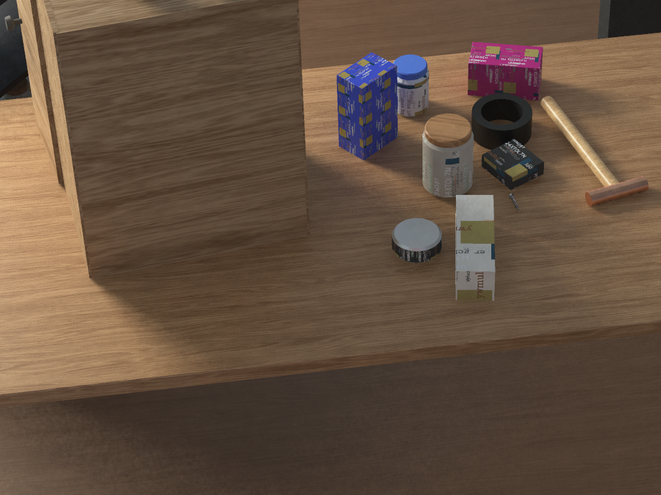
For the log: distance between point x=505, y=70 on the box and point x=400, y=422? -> 3 ft
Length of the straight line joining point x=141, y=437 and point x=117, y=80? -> 4.3 ft
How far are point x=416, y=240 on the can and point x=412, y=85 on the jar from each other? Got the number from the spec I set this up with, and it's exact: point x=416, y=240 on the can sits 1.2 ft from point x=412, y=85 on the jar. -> 1.2 ft
